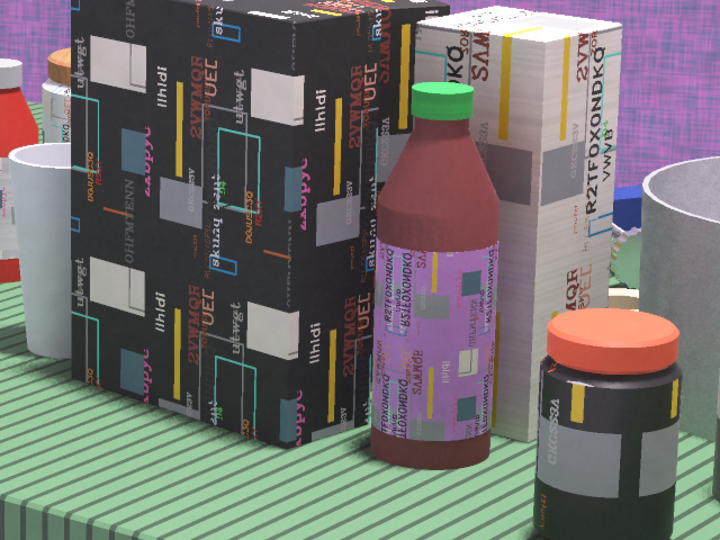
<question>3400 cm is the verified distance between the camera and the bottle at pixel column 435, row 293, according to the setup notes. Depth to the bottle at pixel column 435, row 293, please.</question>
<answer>3400 cm can't be right. It looks like about 128.6 cm.</answer>
